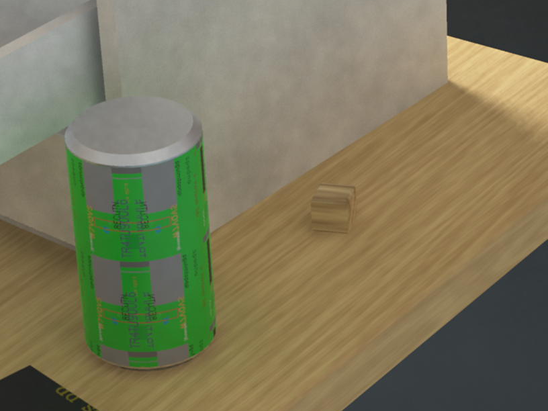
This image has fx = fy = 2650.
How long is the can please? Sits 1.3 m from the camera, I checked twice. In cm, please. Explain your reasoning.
Depth = 130.0 cm, as given
Edge pixels: (129, 97), (157, 369)
Span in the image = sqrt((157 - 129)^2 + (369 - 97)^2) = 273 px
Physical span = depth * span in the image / focal length = 130.0 * 273 / 2650 = 13.4 cm
